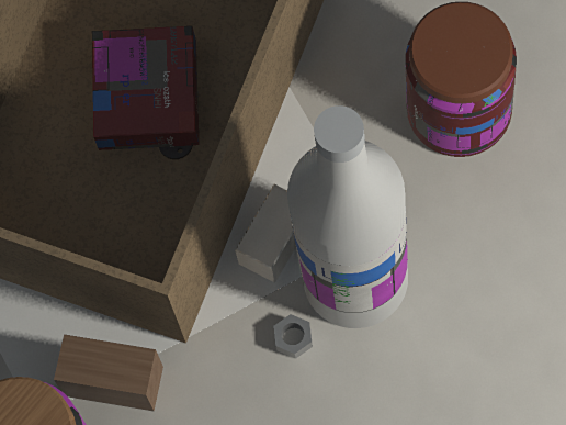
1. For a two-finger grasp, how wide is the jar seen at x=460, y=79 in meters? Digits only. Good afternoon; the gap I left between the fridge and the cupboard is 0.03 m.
0.08
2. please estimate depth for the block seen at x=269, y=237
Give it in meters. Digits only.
1.64
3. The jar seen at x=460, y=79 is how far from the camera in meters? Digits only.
1.58
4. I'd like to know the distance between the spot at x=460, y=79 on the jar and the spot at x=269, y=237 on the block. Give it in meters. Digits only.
0.18
